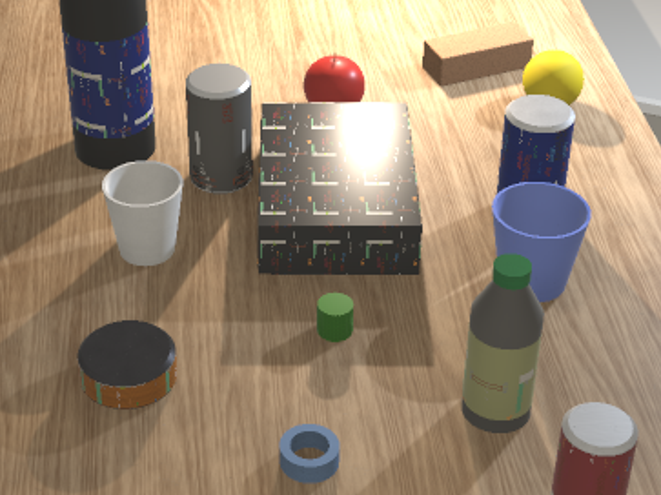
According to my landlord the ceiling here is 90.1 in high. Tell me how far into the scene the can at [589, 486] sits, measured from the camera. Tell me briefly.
Depth: 40.8 in.
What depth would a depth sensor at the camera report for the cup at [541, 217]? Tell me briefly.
It's roughly 54.1 in from the lens.
